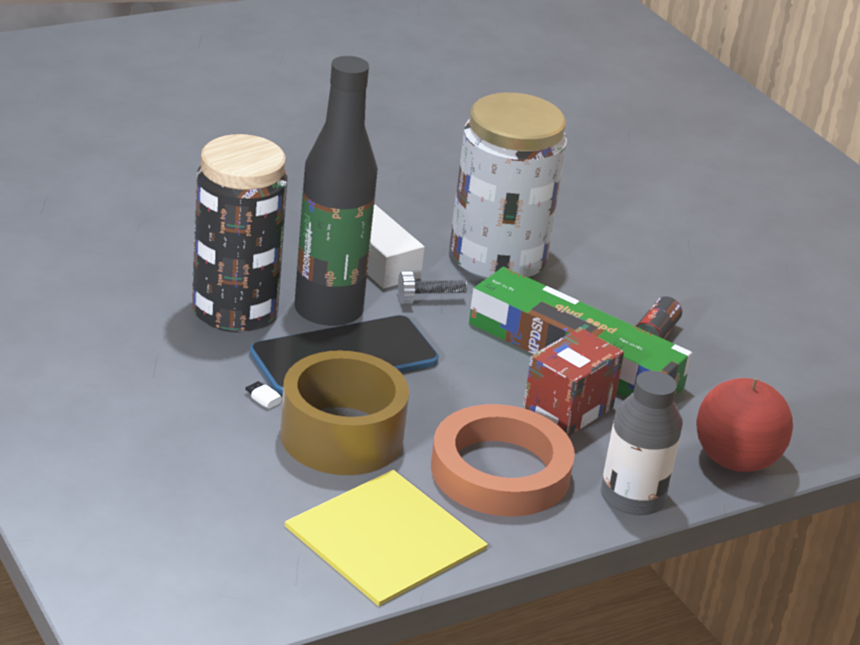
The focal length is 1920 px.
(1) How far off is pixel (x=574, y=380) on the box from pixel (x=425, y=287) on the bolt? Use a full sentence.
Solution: Measured in 3D, the distance from pixel (x=425, y=287) on the bolt to pixel (x=574, y=380) on the box is 0.21 metres.
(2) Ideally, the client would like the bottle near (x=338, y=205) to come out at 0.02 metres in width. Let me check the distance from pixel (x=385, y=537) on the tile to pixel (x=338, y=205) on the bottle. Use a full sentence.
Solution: Pixel (x=385, y=537) on the tile and pixel (x=338, y=205) on the bottle are 0.3 metres apart.
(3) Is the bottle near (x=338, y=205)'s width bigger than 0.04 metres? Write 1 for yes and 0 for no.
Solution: 1
